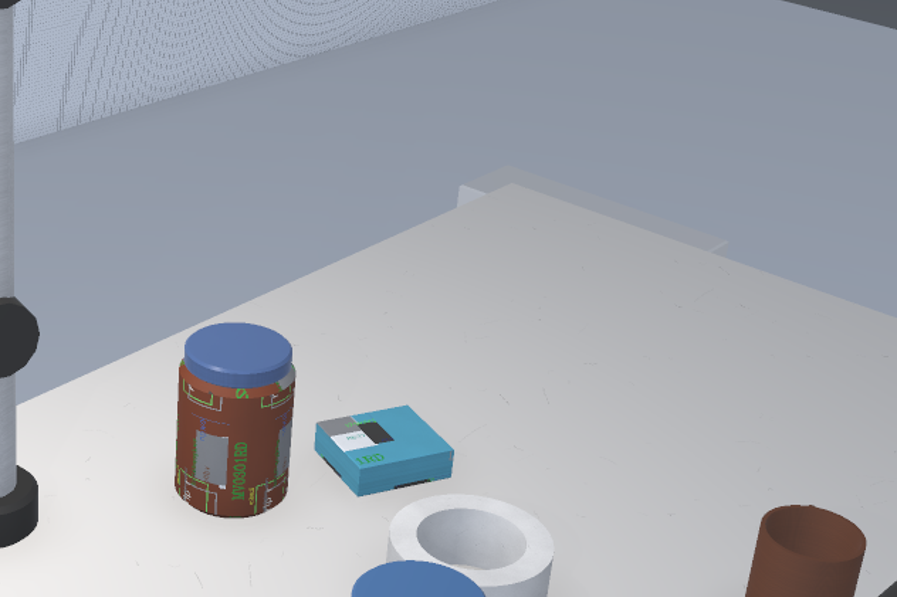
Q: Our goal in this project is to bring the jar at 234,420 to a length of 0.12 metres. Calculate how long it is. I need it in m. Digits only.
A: 0.14
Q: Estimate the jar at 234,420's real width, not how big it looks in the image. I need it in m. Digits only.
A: 0.08
